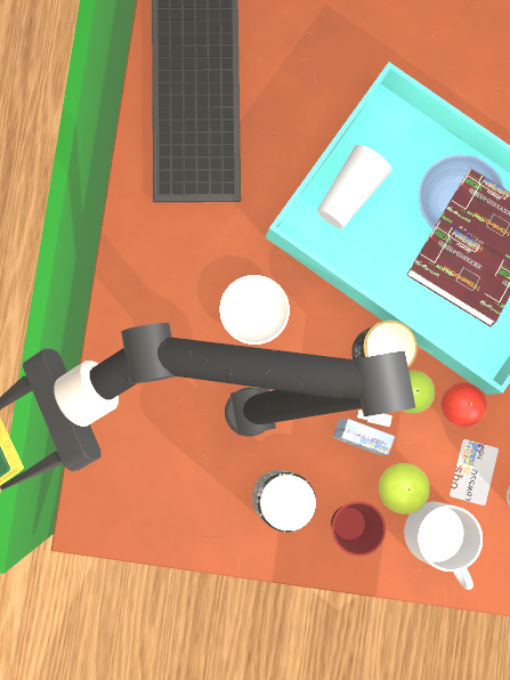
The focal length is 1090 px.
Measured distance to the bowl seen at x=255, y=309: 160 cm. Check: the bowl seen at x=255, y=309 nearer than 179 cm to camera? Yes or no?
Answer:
yes
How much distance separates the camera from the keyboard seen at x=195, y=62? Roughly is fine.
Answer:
162 cm
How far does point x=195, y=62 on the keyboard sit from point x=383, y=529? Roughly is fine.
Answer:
73 cm
